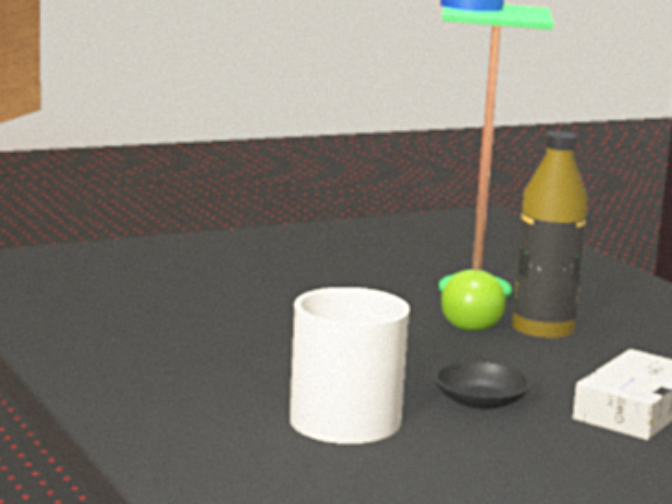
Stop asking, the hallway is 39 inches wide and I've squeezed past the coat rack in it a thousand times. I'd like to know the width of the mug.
In reality, the mug is 3.4 inches wide.
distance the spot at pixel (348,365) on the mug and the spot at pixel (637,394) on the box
The 3D distance between the spot at pixel (348,365) on the mug and the spot at pixel (637,394) on the box comes to 9.8 inches.
